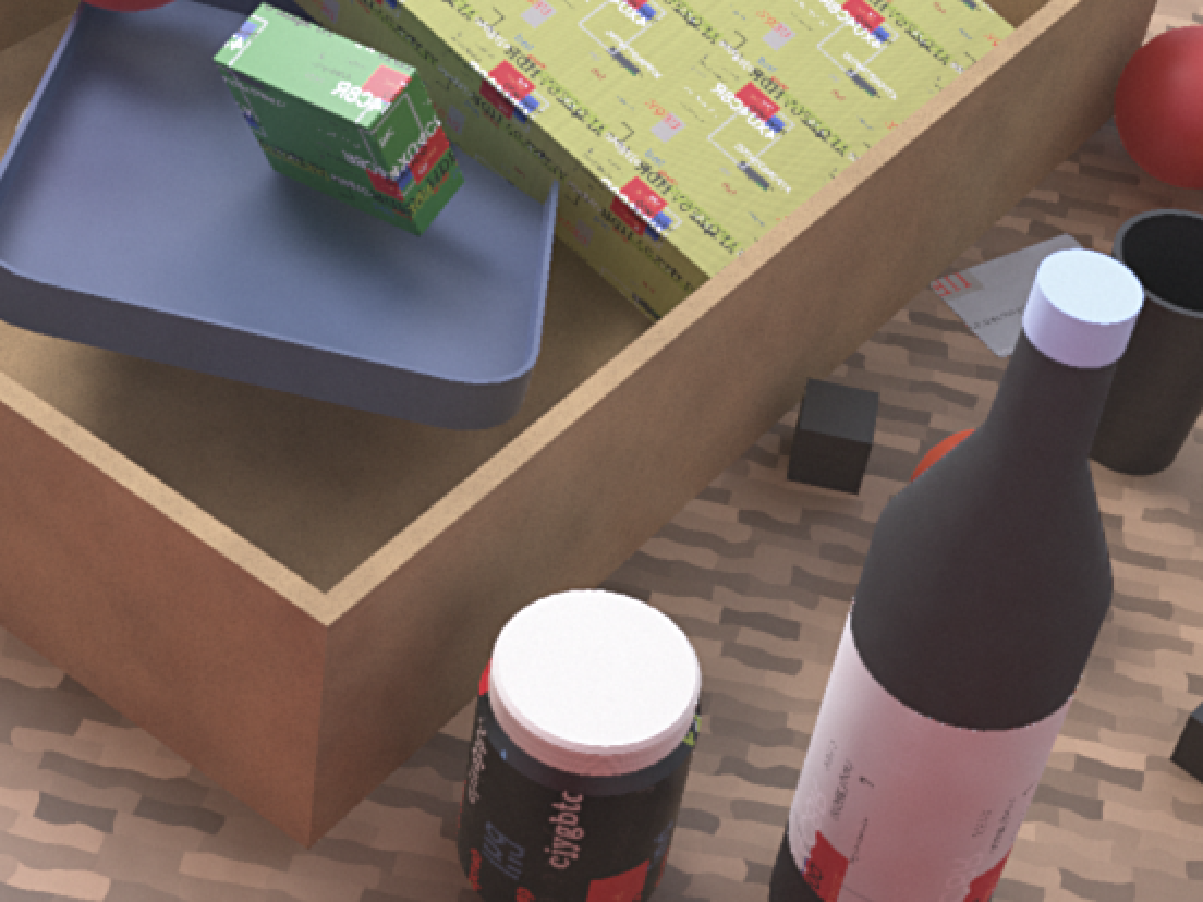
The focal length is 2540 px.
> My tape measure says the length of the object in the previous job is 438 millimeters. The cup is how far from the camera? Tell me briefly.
Looks like 1028 millimeters.
